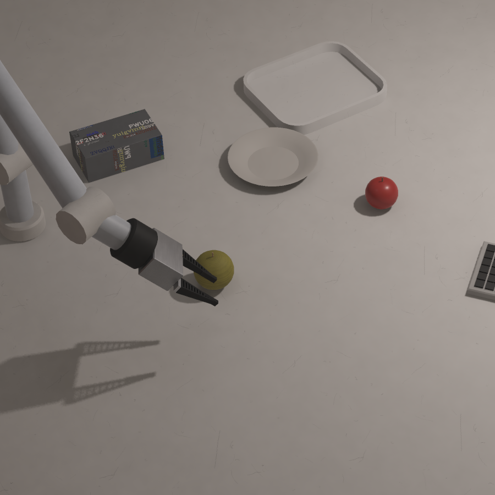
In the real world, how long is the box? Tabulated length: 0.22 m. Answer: 0.22 m
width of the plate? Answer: around 0.22 m
